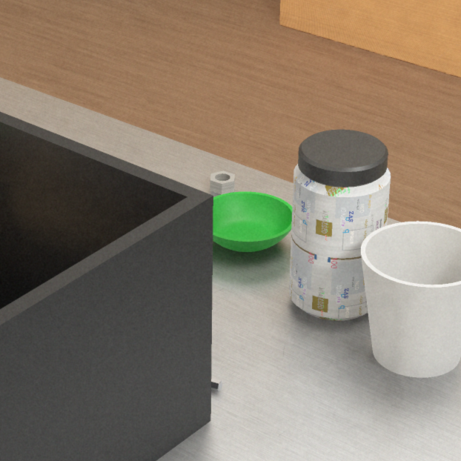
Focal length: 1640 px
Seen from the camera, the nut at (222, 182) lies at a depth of 1328 millimeters.
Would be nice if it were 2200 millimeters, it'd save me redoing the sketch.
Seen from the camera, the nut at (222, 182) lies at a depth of 1328 millimeters.
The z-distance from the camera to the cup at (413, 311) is 1069 millimeters.
